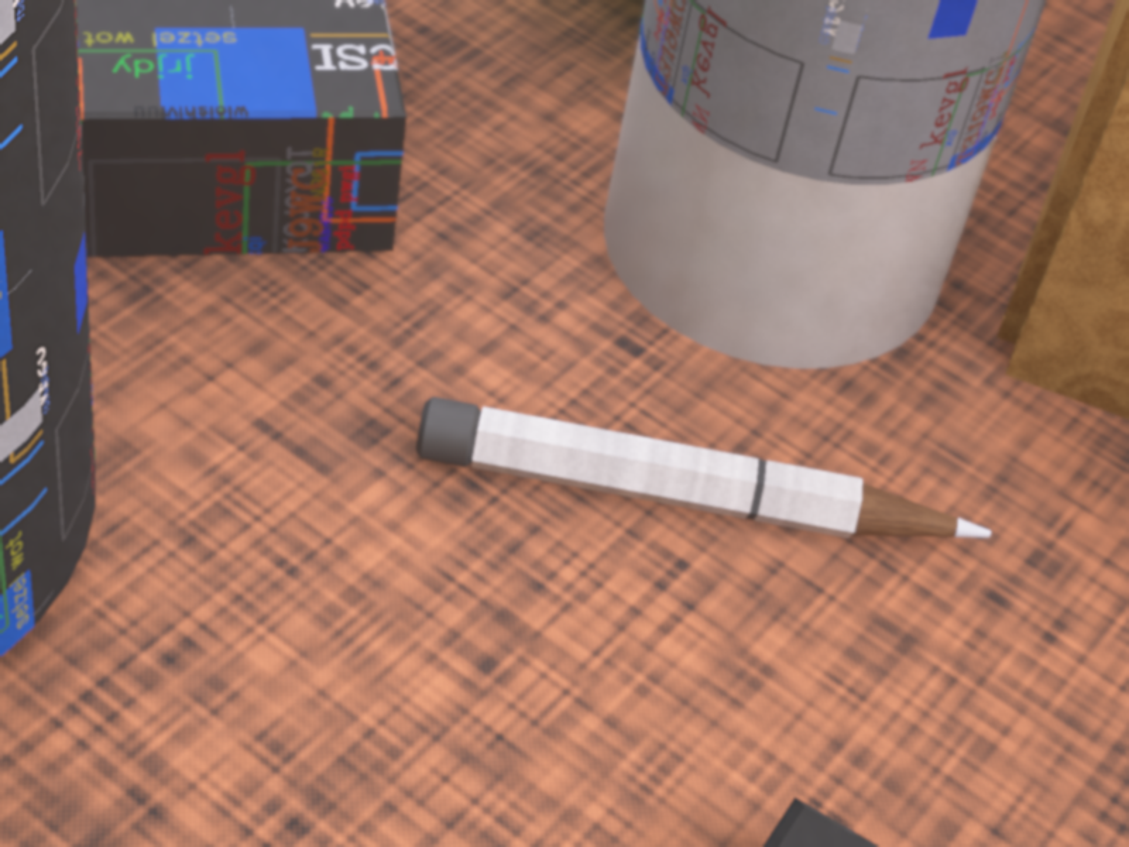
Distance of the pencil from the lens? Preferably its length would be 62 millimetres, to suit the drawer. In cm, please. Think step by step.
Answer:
Real size ≈ 8.8 cm
Edge pixels: (420, 426), (990, 534)
Size in the image = √((990 - 420)² + (534 - 426)²) = 580 px
Focal length ≈ 2100 px
Distance = focal length · real size / size in the image = 2100 · 8.8 / 580 = 31.9 cm
